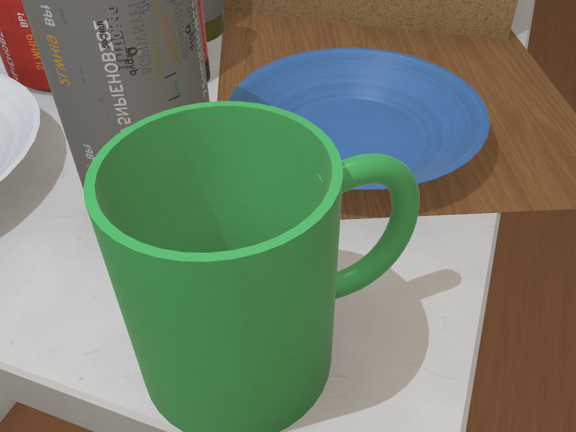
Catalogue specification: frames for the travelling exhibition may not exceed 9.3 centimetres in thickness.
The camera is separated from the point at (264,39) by 42.8 centimetres.
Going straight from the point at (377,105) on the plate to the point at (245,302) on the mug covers 22.9 centimetres.
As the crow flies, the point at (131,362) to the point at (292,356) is 7.9 centimetres.
